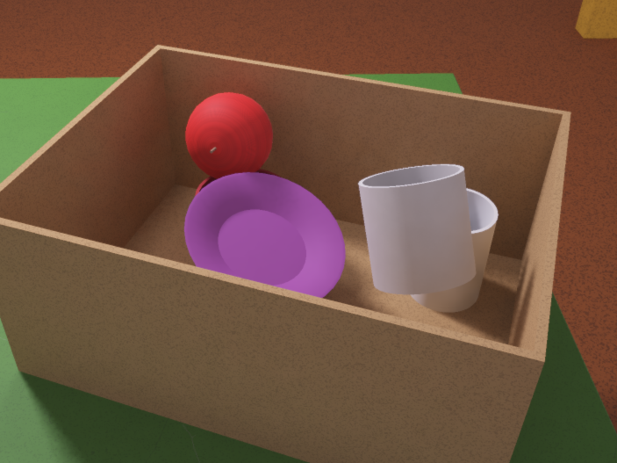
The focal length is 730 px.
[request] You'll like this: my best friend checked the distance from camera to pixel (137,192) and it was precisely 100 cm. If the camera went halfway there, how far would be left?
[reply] That would be 50 cm.
